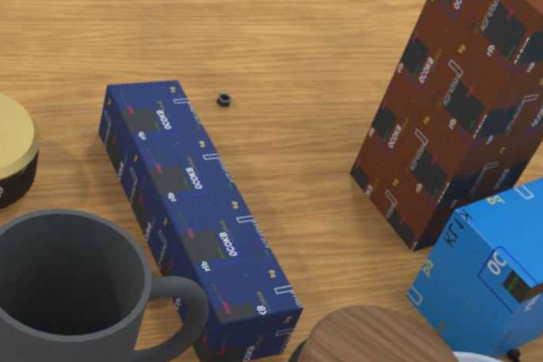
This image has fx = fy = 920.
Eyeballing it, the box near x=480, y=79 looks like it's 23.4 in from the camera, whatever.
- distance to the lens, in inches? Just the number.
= 20.6
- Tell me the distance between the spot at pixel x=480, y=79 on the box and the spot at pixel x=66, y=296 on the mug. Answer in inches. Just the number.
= 10.2
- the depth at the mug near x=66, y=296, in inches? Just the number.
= 18
